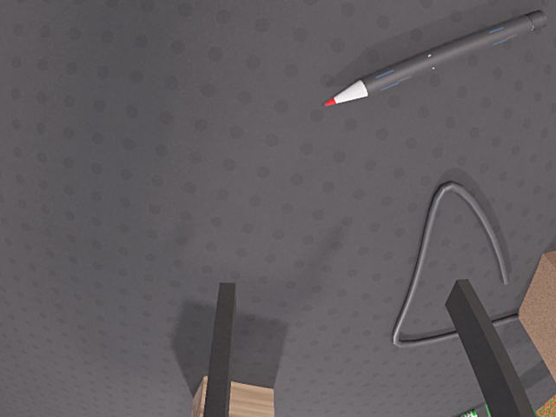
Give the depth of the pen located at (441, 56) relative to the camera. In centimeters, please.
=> 15.1 cm
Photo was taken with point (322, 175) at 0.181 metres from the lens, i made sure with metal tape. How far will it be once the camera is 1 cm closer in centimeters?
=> 17.1 cm
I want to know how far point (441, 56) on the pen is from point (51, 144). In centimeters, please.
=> 19.9 cm
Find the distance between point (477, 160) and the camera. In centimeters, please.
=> 18 cm
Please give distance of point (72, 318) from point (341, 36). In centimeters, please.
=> 25.6 cm
